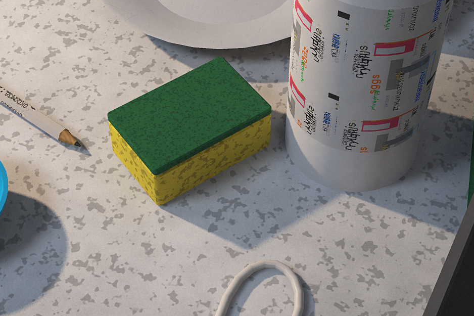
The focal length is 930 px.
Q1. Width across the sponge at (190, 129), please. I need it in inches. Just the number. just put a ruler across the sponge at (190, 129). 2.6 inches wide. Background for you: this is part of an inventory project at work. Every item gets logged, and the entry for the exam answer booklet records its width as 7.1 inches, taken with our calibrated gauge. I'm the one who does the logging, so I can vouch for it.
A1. 2.6

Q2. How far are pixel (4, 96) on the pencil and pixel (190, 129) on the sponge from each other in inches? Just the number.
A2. 5.5

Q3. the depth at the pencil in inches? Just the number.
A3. 24.7

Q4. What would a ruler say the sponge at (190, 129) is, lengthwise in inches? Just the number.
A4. 3.8

